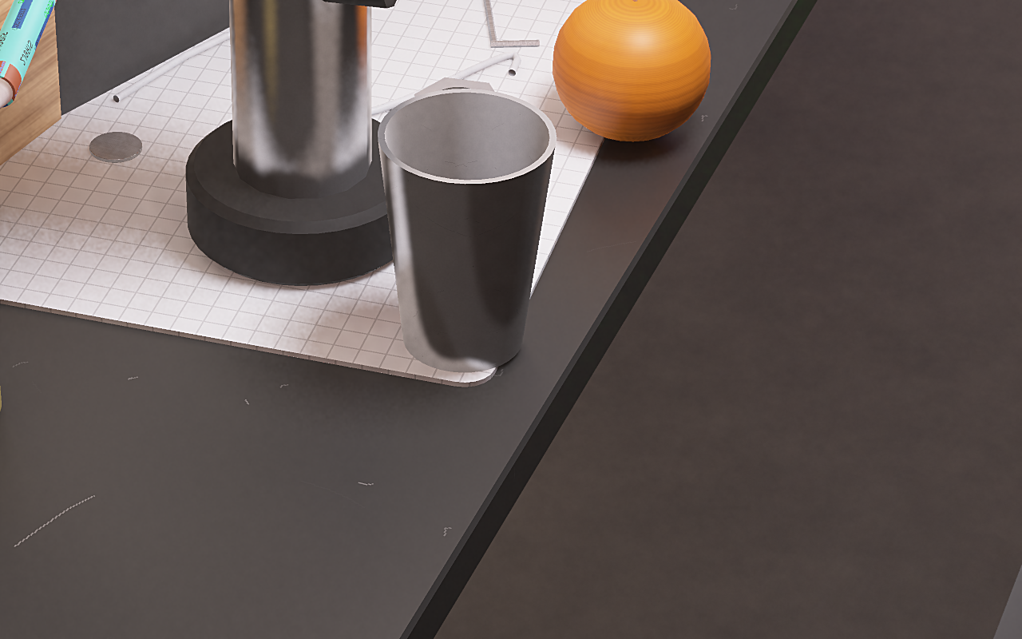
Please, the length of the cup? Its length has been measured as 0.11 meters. 0.11 meters
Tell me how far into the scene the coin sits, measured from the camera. Around 1.4 meters
